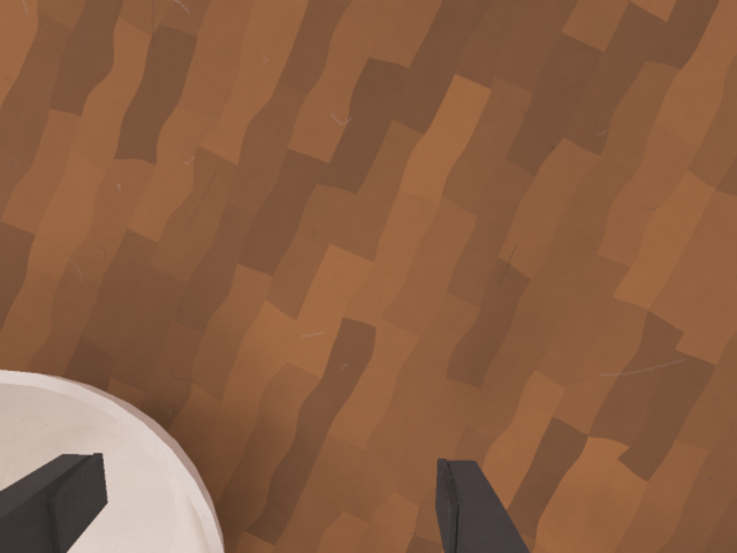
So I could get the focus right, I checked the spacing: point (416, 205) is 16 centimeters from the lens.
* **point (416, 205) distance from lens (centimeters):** 16
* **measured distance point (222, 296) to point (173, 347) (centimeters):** 2.6
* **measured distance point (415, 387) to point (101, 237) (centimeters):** 12.3
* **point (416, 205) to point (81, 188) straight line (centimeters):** 11.8
